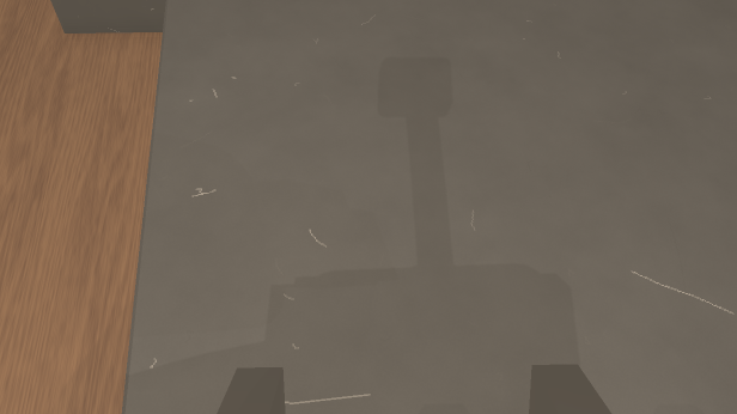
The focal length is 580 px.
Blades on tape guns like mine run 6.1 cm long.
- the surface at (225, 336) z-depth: 26.5 cm.
